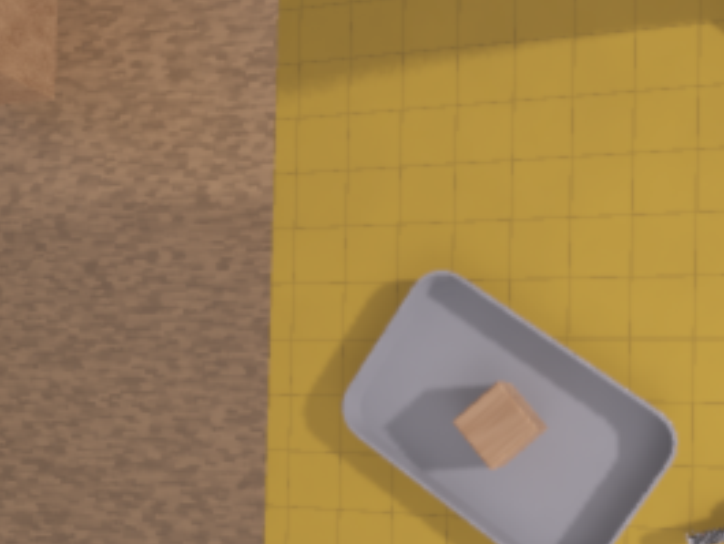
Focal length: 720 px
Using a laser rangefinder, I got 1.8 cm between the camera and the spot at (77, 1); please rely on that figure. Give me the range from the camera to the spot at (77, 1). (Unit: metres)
1.8 cm can't be right. It looks like about 1.8 m.
